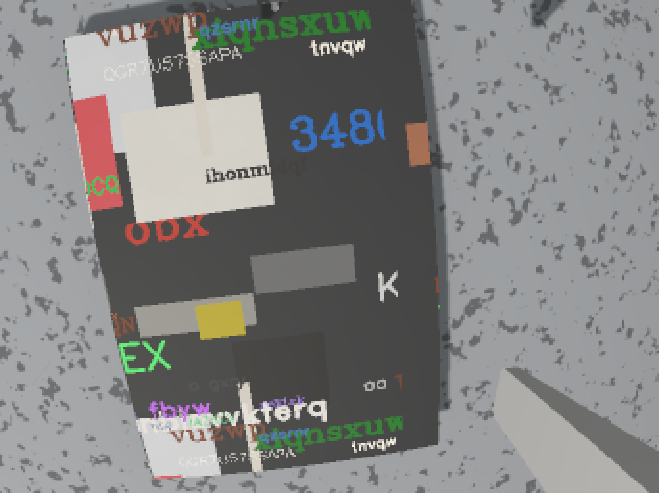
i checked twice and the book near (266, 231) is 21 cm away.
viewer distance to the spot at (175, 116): 19 cm
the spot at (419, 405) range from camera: 24 cm
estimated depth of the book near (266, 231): 21 cm
